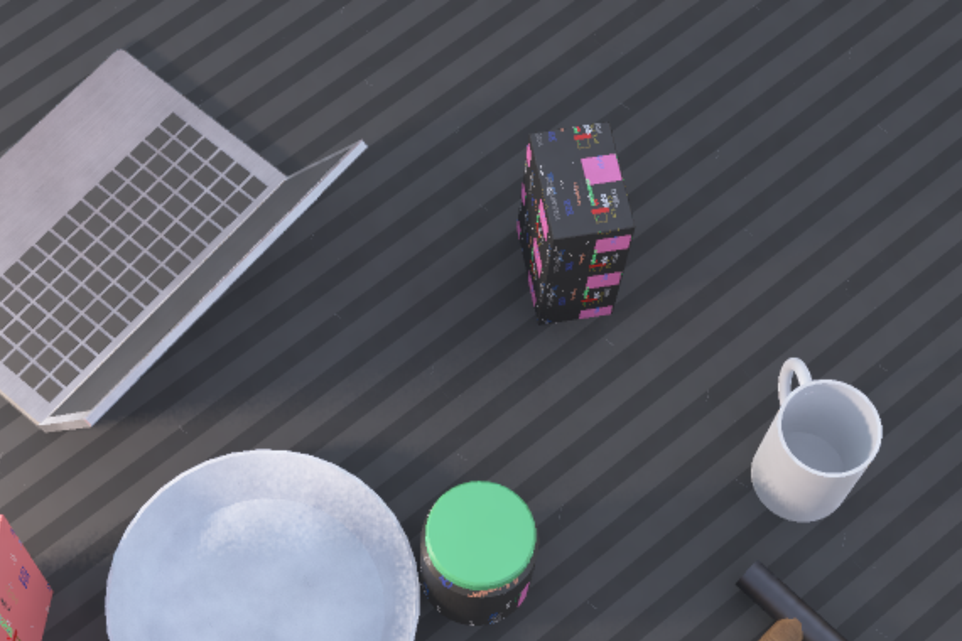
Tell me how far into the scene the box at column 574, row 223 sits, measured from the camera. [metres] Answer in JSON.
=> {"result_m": 1.38}
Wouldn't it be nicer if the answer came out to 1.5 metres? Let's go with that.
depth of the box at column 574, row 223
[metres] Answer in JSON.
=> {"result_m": 1.38}
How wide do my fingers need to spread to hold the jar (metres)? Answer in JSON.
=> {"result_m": 0.09}
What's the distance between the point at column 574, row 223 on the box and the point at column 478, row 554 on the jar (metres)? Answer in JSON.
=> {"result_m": 0.26}
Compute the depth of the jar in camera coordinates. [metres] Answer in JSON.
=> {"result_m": 1.34}
